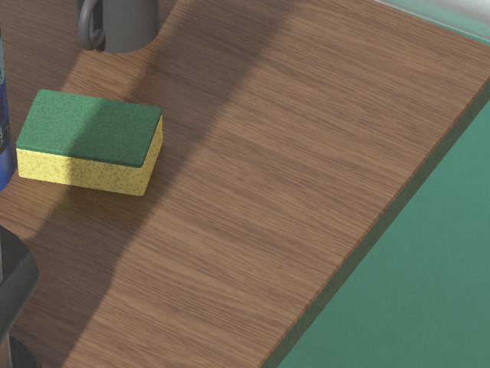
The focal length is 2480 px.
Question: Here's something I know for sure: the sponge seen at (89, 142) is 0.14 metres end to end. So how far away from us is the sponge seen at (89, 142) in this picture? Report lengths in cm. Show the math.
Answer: Actual span = 14.0 cm (from the question)
Edges: (21, 131), (158, 153)
Apparent span = sqrt((158 - 21)^2 + (153 - 131)^2) = 139 px
Depth = focal length * actual span / apparent span = 2480 * 14.0 / 139 = 249.8 cm
